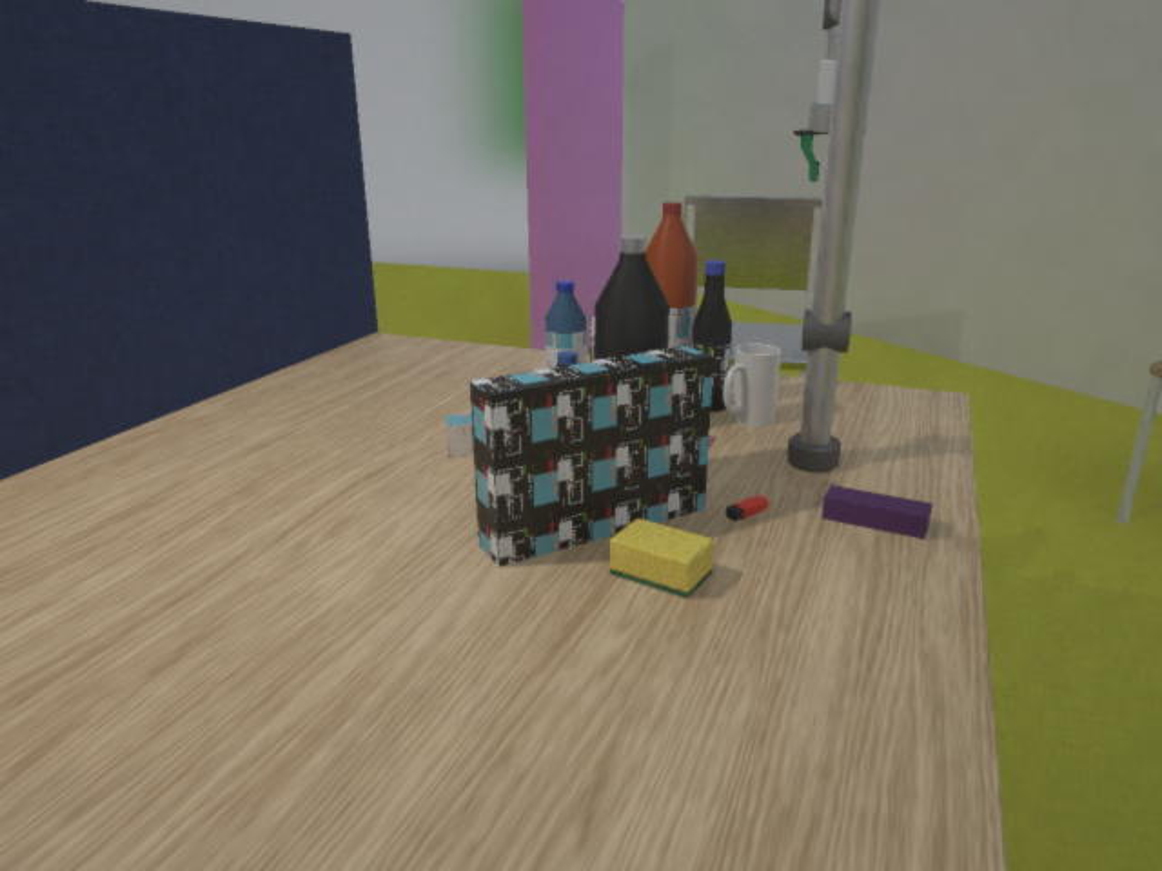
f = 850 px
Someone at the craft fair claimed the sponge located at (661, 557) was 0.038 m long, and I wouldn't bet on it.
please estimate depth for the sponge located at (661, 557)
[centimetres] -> Approximately 83.1 cm.
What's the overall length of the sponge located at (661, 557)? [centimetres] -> Approximately 10.3 cm.
